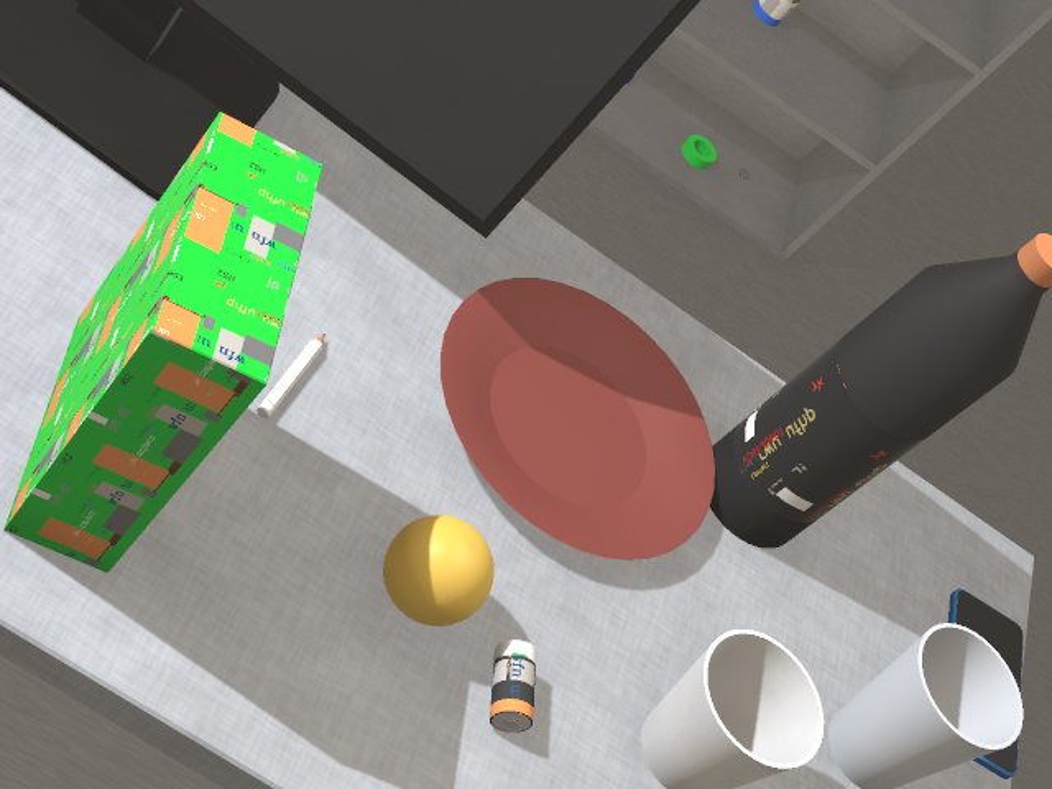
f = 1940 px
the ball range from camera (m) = 1.13
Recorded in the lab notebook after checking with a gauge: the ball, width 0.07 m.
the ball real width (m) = 0.07
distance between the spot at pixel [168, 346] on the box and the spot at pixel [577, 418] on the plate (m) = 0.5
